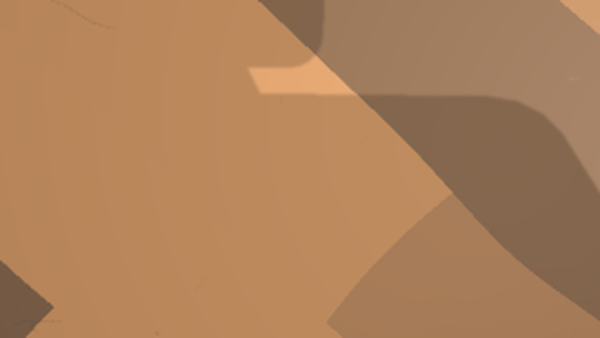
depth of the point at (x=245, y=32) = 0.166 metres
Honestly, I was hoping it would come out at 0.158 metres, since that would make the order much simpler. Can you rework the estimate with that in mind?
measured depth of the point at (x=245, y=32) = 0.166 metres
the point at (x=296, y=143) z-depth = 0.166 metres
